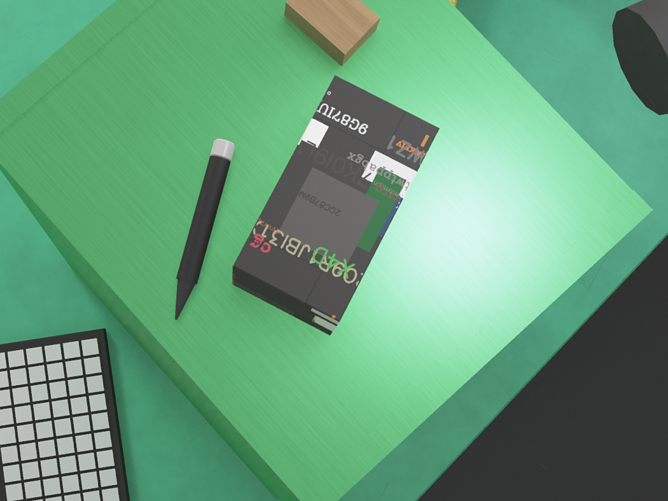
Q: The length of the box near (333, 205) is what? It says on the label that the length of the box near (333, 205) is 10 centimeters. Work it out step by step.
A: Real size = 10.0 cm (given)
There's nothing to calculate: the length is 10.0 cm.
